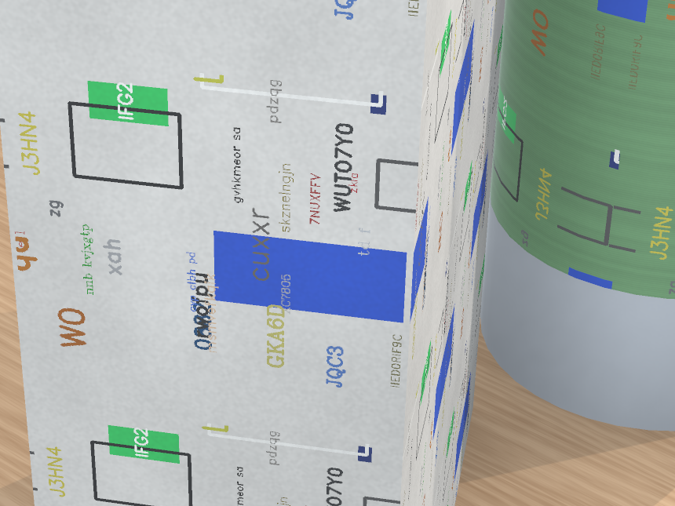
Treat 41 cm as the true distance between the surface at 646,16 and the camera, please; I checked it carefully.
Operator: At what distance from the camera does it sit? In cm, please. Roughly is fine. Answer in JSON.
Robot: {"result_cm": 41}
